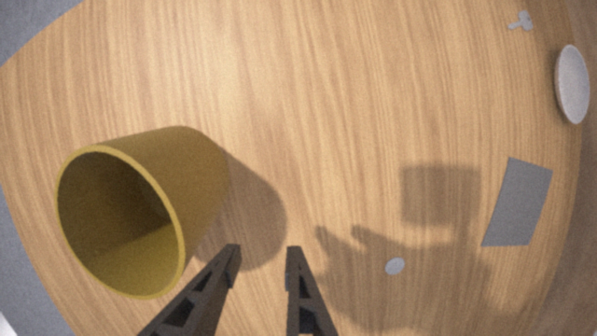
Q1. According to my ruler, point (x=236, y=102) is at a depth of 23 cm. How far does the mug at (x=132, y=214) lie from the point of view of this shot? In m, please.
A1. approx. 0.213 m

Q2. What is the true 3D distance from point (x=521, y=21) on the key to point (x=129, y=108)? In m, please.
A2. approx. 0.485 m

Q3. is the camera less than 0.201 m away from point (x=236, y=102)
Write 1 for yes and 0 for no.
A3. 0

